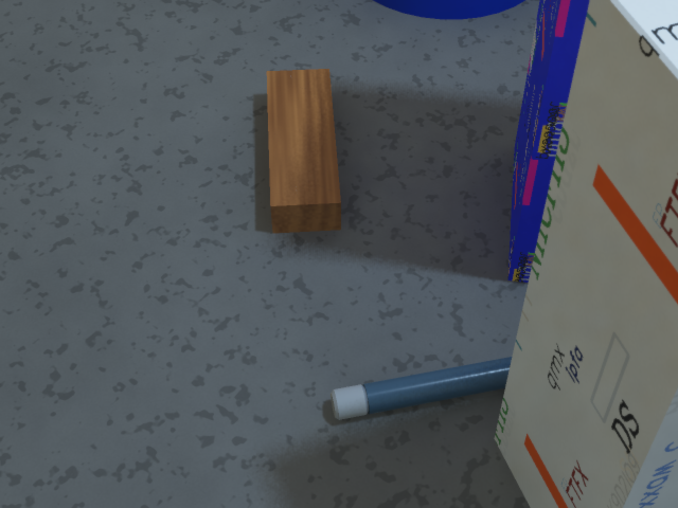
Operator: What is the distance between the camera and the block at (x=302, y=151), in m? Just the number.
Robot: 0.405
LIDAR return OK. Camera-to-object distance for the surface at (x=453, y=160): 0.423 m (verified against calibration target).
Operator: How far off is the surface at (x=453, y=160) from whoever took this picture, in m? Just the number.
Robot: 0.423
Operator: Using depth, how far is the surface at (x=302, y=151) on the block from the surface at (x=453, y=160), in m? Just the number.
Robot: 0.064
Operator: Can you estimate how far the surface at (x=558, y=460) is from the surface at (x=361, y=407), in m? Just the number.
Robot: 0.074
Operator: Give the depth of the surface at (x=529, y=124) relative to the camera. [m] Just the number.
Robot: 0.358
